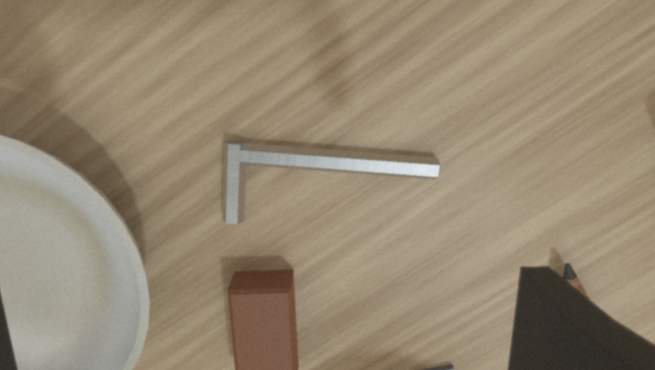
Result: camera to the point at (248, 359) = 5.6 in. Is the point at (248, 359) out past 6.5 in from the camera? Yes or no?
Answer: no
